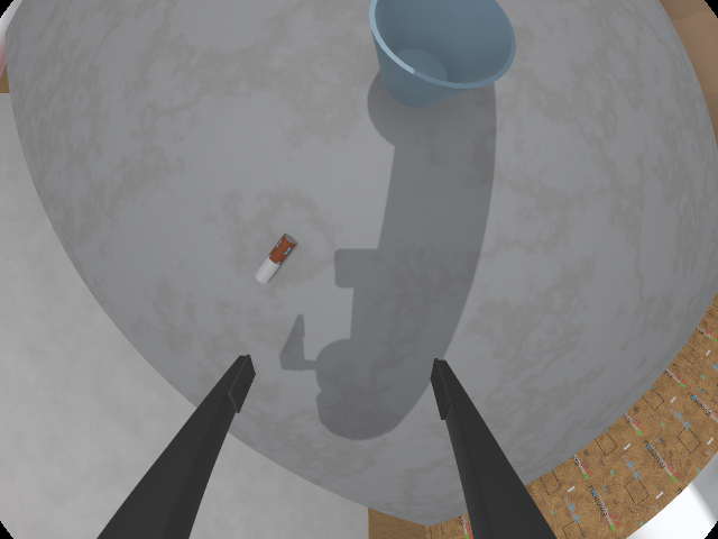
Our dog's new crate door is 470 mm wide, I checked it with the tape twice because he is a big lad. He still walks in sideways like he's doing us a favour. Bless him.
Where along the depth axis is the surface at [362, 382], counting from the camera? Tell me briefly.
Roughly 296 mm.

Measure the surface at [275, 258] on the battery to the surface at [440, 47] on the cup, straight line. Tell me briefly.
Estimated: 233 mm.

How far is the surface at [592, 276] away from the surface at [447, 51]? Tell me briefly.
Straight line: 300 mm.

